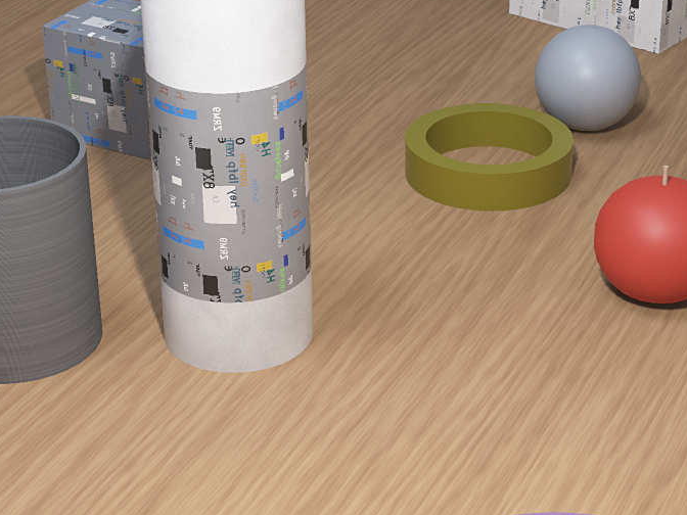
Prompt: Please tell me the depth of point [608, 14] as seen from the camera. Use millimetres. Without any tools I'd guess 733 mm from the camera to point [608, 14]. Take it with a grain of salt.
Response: 1253 mm

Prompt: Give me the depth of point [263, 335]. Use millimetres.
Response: 878 mm

